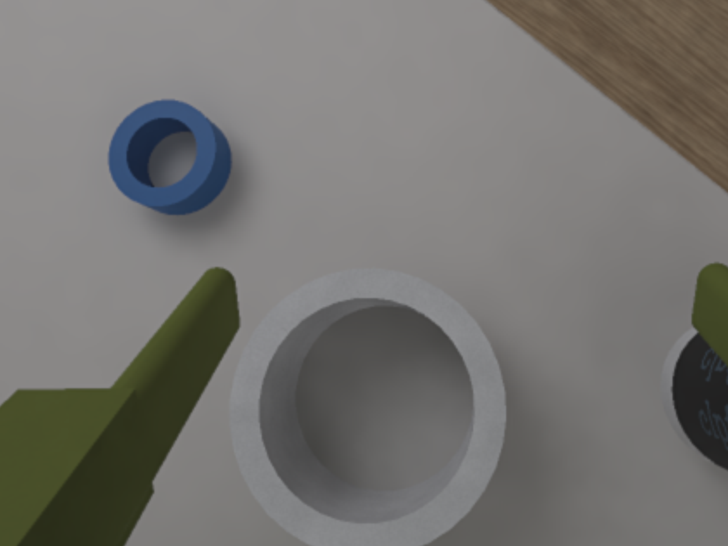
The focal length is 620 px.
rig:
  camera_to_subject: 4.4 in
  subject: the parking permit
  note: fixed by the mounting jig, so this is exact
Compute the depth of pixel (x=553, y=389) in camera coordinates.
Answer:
10.2 in.
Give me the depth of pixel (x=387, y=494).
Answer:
10.2 in.
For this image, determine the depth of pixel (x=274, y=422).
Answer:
9.6 in.
